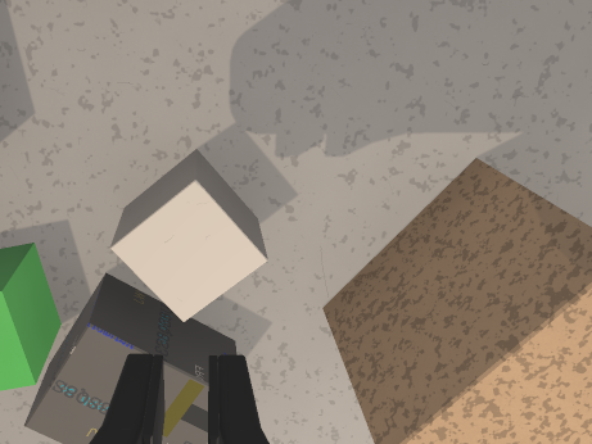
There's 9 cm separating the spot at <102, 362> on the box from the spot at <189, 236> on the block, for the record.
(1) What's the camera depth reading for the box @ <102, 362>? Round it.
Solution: Roughly 30 cm
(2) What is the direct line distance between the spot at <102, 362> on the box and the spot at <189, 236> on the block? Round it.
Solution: 9 cm
